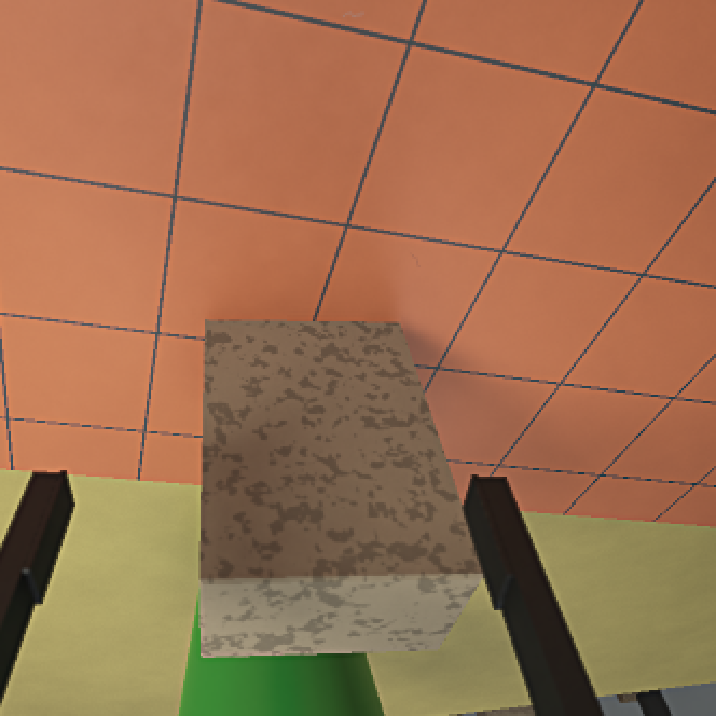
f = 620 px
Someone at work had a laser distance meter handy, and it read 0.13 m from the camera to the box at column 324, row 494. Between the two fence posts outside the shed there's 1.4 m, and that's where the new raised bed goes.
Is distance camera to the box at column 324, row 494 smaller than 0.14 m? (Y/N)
Y.
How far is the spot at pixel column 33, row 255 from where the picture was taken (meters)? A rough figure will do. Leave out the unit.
0.14
